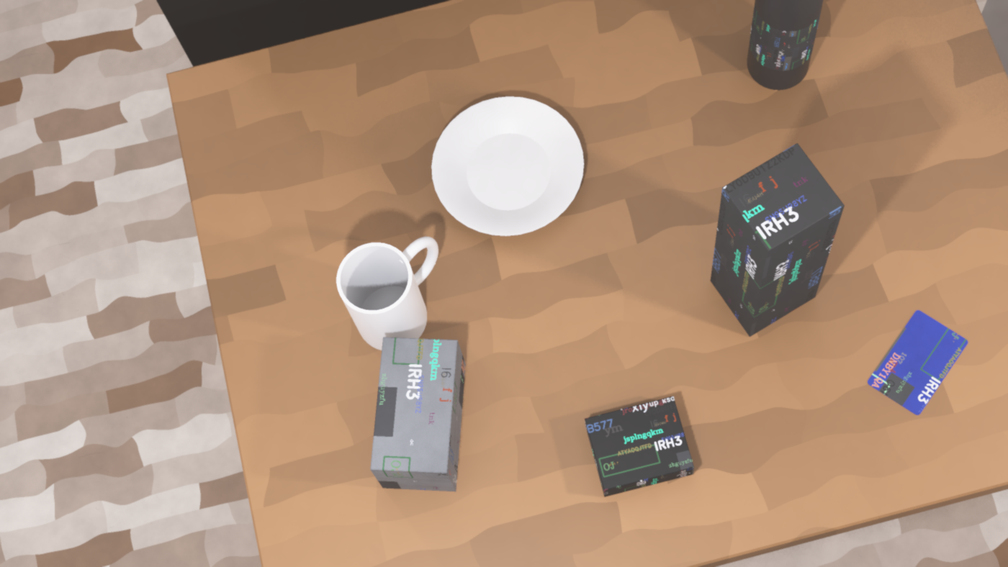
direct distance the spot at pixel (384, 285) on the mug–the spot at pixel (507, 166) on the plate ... 0.17 meters
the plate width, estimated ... 0.14 meters
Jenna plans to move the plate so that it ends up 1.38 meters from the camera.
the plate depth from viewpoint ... 1.51 meters
